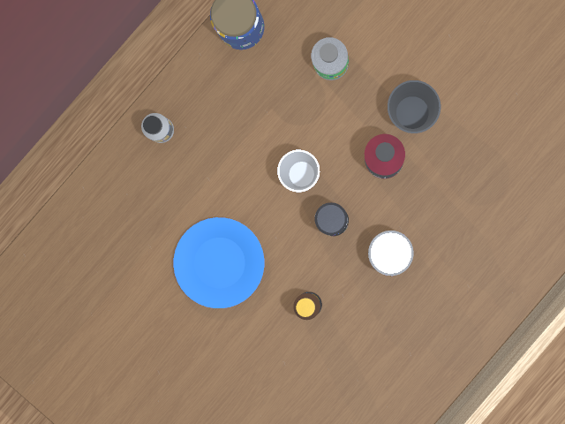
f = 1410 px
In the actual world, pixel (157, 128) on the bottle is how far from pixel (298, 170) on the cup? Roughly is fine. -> 25 cm
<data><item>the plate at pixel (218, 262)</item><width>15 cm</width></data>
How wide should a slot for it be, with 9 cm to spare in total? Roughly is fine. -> 24 cm
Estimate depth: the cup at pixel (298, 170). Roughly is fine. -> 239 cm
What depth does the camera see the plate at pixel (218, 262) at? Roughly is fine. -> 239 cm
